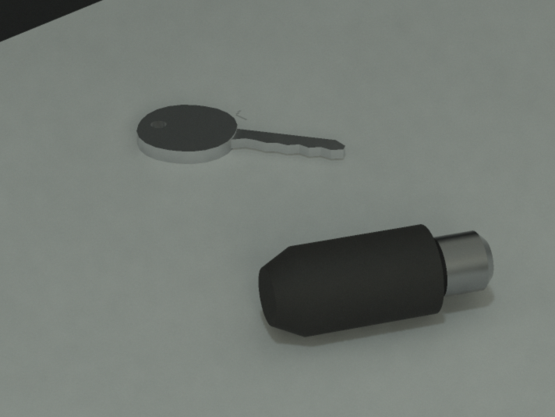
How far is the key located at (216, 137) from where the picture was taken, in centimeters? 64.7
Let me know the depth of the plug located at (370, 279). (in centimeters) 56.3
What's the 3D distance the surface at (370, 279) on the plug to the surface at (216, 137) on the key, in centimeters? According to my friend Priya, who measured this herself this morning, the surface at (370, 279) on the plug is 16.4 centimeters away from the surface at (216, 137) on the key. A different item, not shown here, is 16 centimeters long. 16.4
